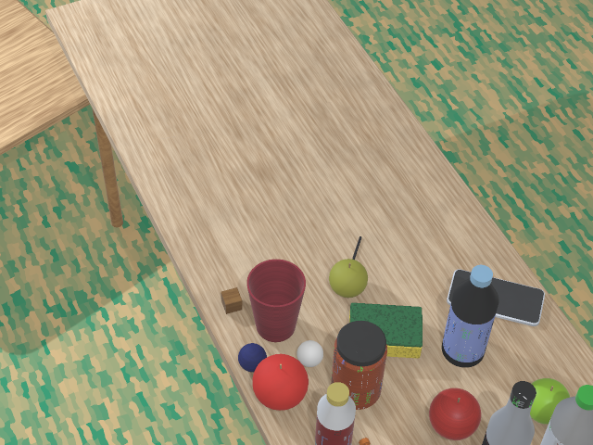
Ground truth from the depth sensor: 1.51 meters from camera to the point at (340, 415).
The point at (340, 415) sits 1.51 meters from the camera.
